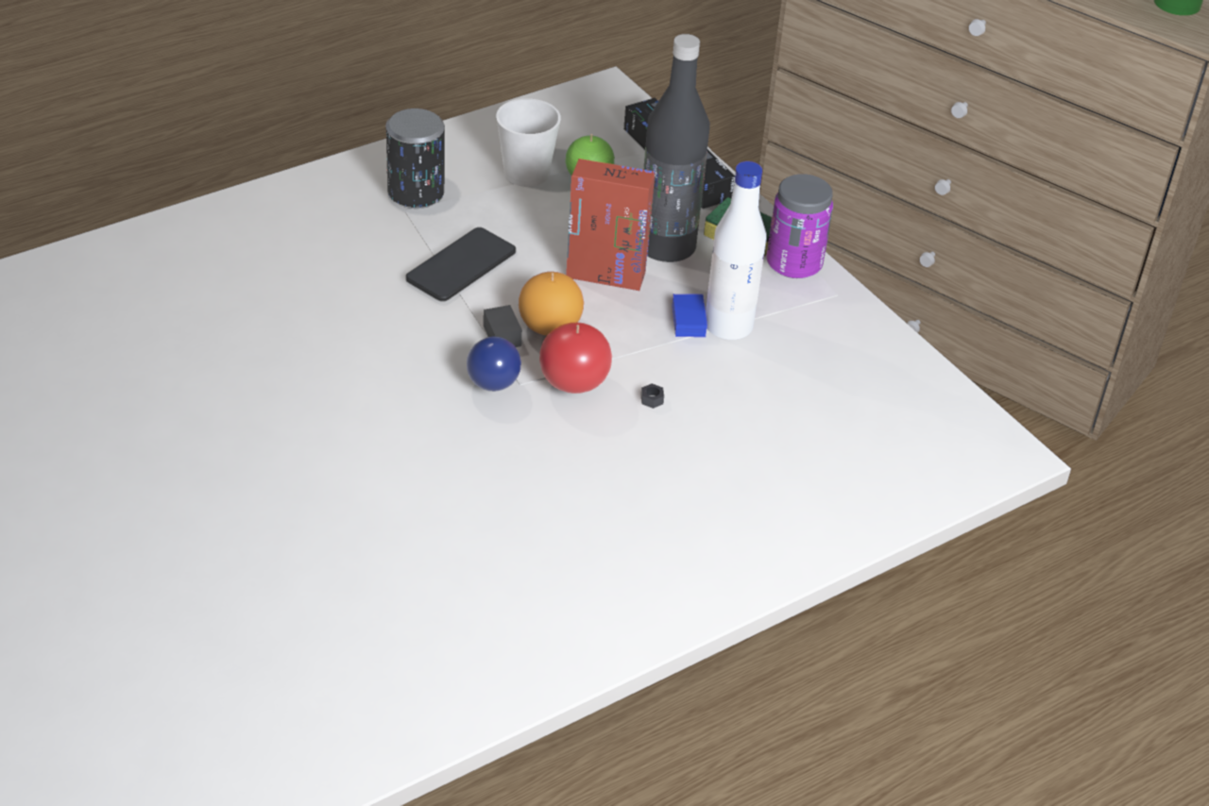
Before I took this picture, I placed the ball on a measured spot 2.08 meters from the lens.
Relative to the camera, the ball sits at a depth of 2.08 meters.
